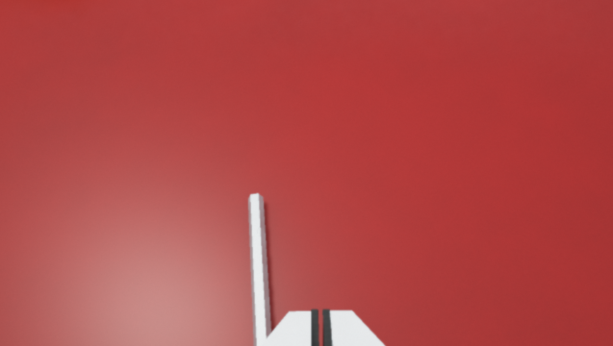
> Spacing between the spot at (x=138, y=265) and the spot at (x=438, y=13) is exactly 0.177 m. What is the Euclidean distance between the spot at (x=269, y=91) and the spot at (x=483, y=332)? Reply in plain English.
It comes to 0.133 m.
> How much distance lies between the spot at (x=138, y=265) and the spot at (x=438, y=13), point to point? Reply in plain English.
I get 0.177 m.
